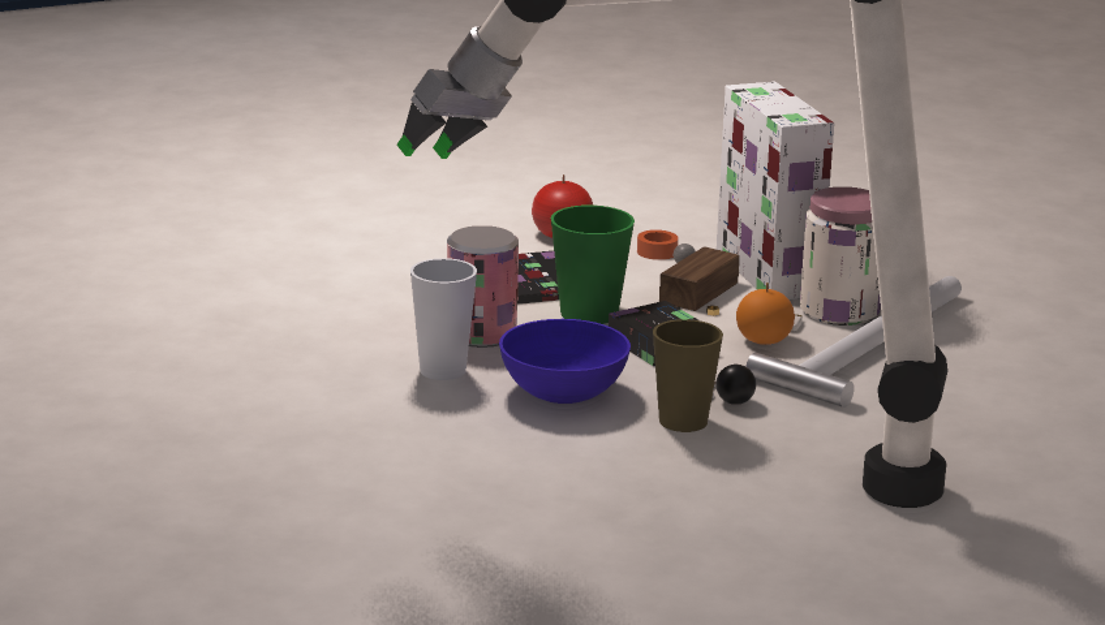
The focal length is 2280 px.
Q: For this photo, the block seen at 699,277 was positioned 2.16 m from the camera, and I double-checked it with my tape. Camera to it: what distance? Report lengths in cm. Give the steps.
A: Distance from the camera ≈ 216.0 cm, as given
So the depth is 216.0 cm.
